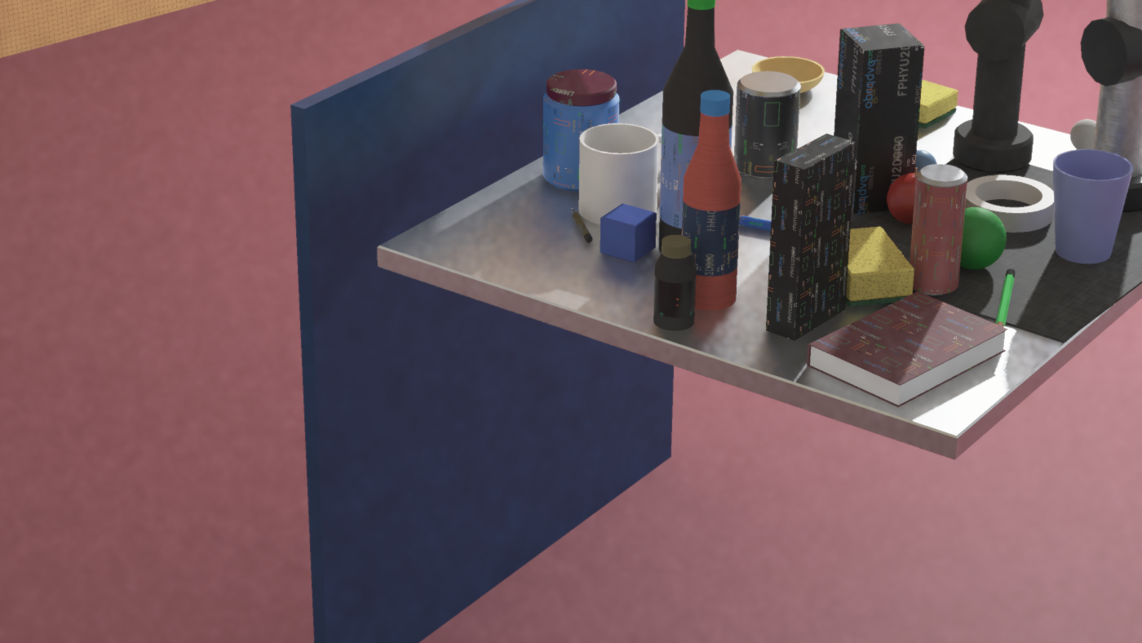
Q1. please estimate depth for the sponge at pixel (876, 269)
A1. It's 2.7 m away.

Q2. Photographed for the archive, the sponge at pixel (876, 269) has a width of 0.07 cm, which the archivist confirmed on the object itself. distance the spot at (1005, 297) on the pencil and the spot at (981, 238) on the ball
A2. 0.08 m

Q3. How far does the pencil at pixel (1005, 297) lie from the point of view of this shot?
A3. Around 2.71 m.

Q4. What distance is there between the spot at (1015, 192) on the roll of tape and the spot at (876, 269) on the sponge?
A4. roughly 0.33 m

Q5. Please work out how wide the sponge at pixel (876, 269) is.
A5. It looks closer to 0.07 m, so I'd double-check that 0.07 cm.

